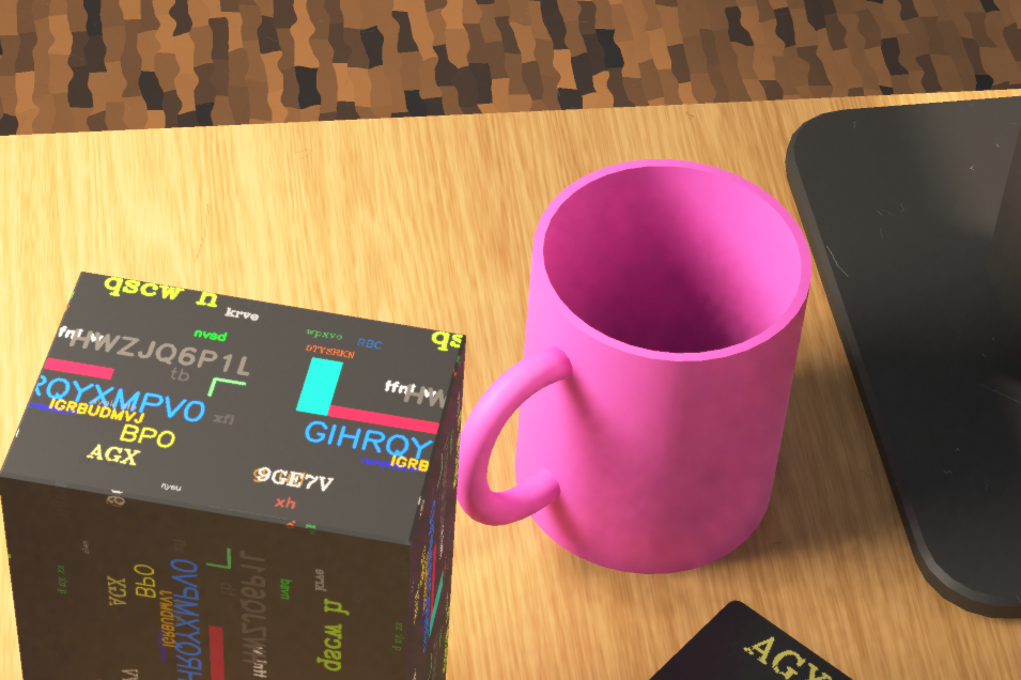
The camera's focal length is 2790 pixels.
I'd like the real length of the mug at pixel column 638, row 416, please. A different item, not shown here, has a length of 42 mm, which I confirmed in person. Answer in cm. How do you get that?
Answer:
Distance ≈ 83.9 cm
Edges: (582, 558), (721, 169)
Size in the image = sqrt((721 - 582)^2 + (558 - 169)^2) = 413 px
Real size = distance * size in the image / focal length = 83.9 * 413 / 2790 = 12.4 cm
